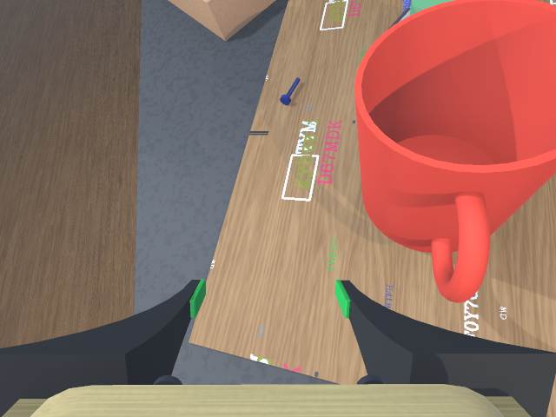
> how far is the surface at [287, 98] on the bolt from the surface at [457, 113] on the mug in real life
0.134 metres or so.
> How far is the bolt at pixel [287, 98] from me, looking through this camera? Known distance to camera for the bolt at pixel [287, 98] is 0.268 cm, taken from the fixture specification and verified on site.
It looks closer to 0.268 metres, so I'd double-check that 0.268 cm.
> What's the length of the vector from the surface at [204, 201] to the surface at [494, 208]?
Looks like 0.203 metres.
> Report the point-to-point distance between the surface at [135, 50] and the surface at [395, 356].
Somewhere around 2.238 metres.
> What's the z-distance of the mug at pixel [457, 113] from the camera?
Depth: 0.195 metres.
